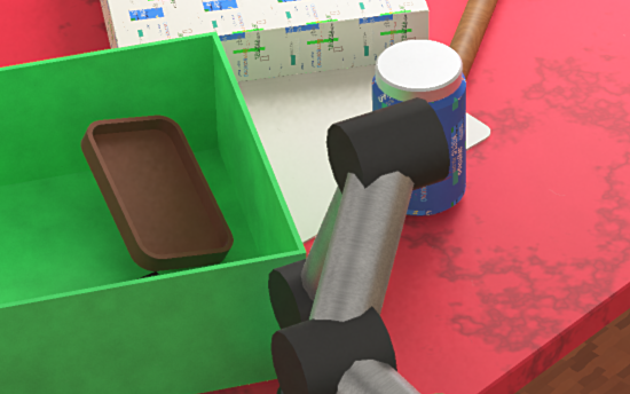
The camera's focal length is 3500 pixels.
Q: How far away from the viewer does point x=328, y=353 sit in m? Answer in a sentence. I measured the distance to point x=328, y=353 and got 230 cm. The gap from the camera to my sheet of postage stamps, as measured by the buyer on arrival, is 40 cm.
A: That's given as 2.3 m.
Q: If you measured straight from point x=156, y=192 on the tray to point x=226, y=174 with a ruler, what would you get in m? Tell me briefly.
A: 0.1 m
